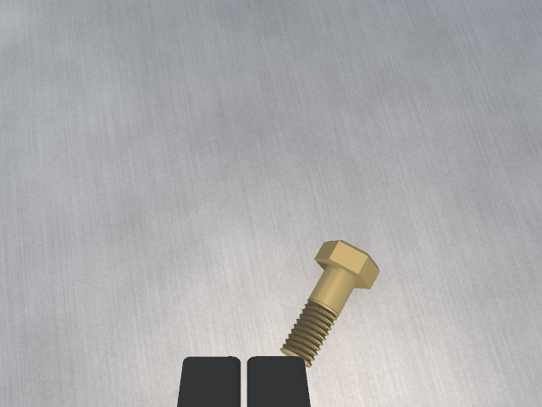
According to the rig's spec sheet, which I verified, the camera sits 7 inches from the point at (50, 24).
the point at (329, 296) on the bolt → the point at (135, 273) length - 2 inches
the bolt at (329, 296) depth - 5 inches
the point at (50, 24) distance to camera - 7 inches
